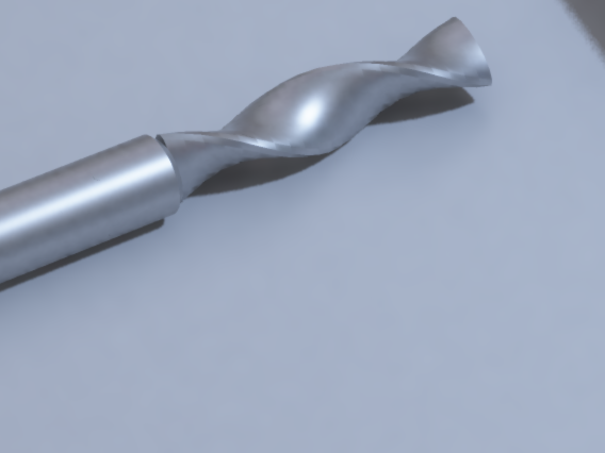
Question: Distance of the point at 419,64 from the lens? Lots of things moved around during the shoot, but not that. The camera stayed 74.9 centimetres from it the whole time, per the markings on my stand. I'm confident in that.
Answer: 74.9 centimetres

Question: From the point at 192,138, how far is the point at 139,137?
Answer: 1.1 centimetres

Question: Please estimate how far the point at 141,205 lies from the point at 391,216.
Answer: 5.2 centimetres

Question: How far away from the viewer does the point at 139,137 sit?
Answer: 72.9 centimetres

